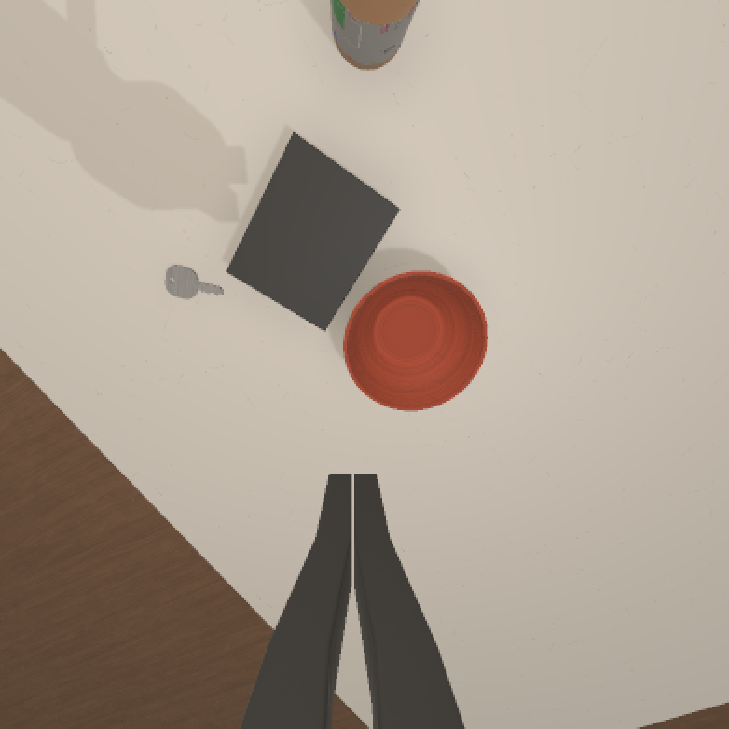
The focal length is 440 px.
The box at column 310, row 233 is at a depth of 354 mm.
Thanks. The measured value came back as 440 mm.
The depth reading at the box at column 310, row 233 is 440 mm.
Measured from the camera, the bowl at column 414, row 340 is 510 mm away.
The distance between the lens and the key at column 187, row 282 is 475 mm.
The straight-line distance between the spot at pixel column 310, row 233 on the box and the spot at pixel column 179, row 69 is 175 mm.
